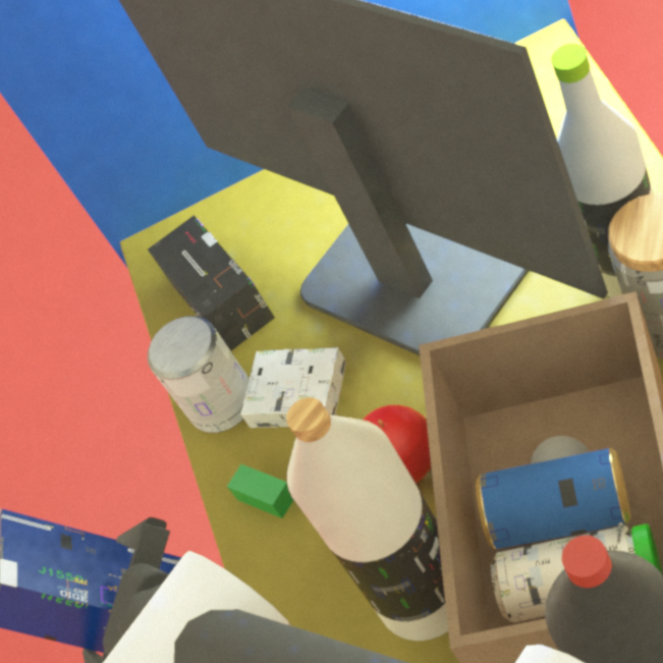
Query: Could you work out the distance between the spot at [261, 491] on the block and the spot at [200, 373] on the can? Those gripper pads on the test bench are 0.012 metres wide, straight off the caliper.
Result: roughly 0.129 metres
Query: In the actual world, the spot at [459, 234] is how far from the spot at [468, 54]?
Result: roughly 0.296 metres
